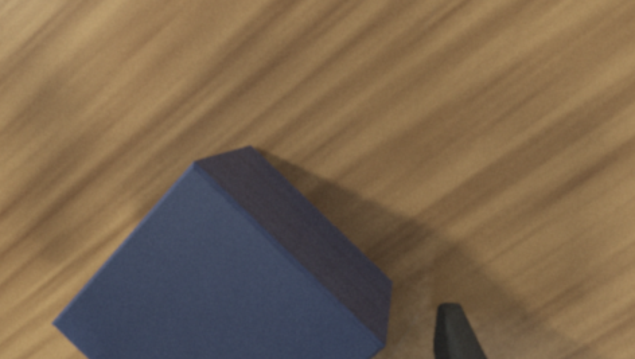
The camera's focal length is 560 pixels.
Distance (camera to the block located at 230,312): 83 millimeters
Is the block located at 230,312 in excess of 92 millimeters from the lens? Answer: No.
